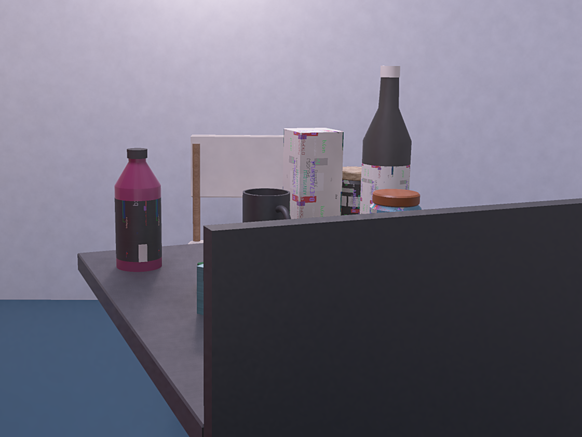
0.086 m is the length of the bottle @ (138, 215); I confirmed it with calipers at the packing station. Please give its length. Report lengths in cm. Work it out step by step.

Actual span ≈ 8.6 cm (as stated)
No estimate is needed, so the answer is 8.6 cm.
